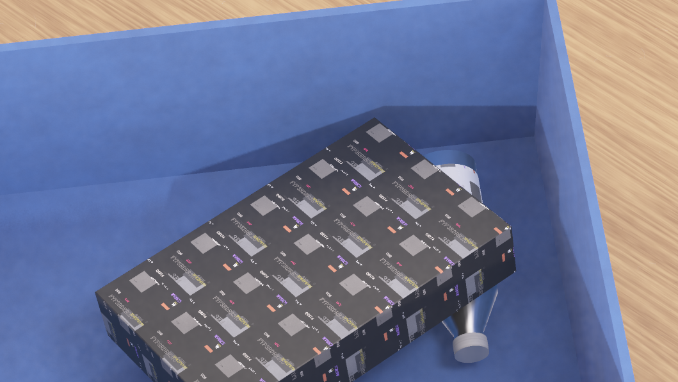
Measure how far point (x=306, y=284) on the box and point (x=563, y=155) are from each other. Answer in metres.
Just about 0.24 m.

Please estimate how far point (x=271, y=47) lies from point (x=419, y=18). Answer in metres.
Approximately 0.13 m.

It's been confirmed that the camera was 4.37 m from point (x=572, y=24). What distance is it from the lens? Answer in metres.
That's given as 4.37 m.

